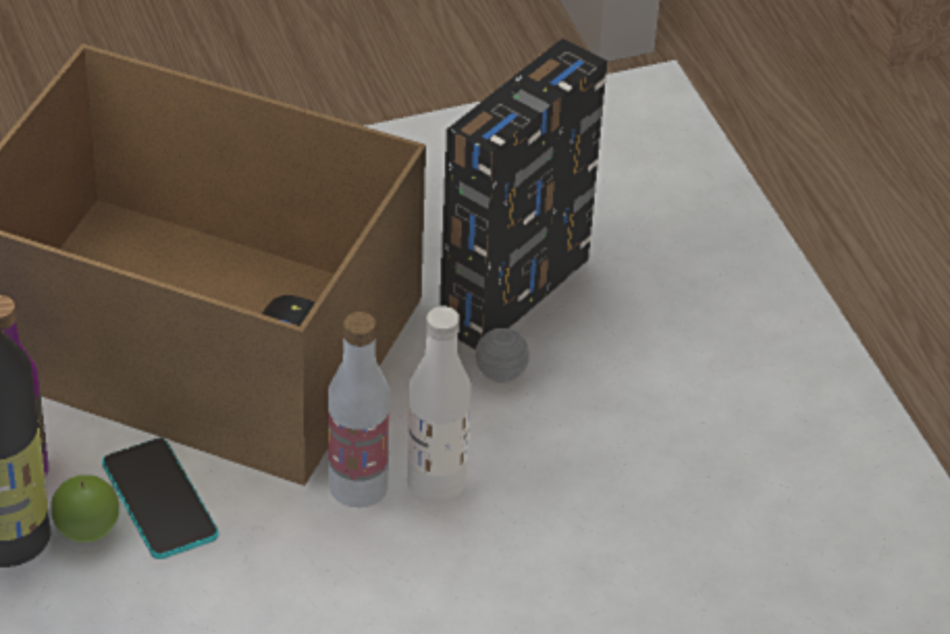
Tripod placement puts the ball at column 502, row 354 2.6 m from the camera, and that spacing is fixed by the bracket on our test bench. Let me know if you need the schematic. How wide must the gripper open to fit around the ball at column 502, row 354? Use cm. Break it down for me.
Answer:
Depth ≈ 260.0 cm, as given
Opposite edges: (477, 355), (529, 355)
Size in pixels = 529 - 477 = 52 px
Focal length ≈ 2640 px
True size = depth × size in pixels / focal length = 260.0 × 52 / 2640 = 5.1 cm
